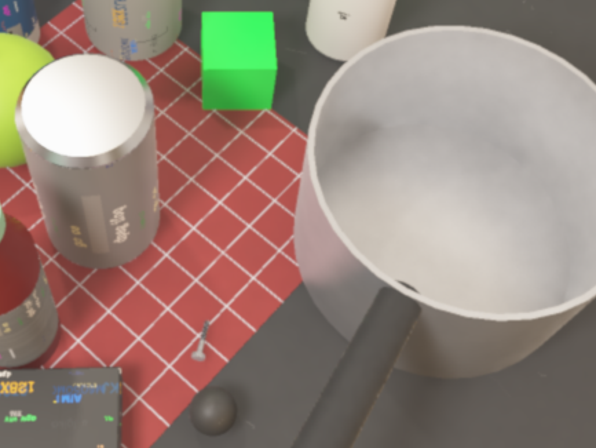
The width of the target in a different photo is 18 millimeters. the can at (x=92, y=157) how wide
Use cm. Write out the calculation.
Depth ≈ 44.0 cm
Opposite edges: (27, 164), (155, 157)
Span in the image = √((155 − 27)² + (164 − 157)²) = 128 px
Focal length ≈ 910 px
Physical span = depth × span in the image ÷ focal length = 44.0 × 128 ÷ 910 = 6.2 cm
